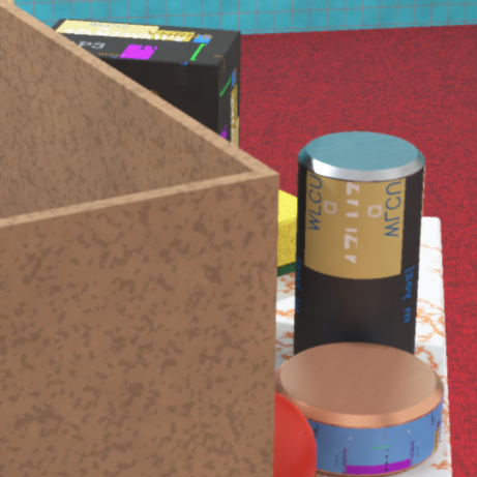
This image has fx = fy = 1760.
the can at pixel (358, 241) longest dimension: 111 mm
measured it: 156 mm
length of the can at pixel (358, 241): 156 mm
